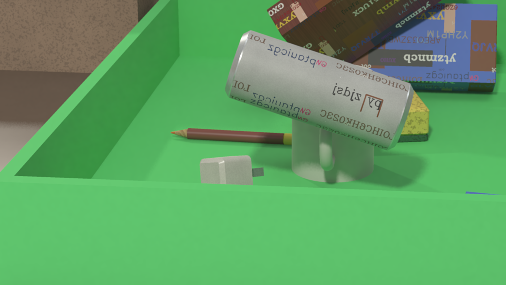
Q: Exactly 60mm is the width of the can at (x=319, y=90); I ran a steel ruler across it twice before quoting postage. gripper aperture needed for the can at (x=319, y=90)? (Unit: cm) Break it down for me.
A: Real size = 6.0 cm (your figure)
So the width is 6.0 cm.
